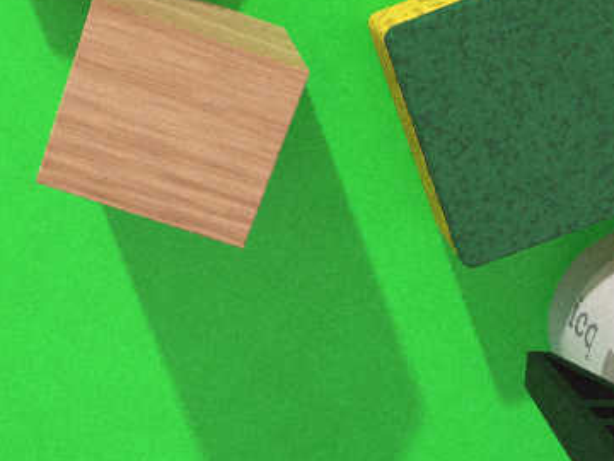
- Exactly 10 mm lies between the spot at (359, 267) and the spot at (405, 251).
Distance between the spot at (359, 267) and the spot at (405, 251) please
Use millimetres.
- 10 mm
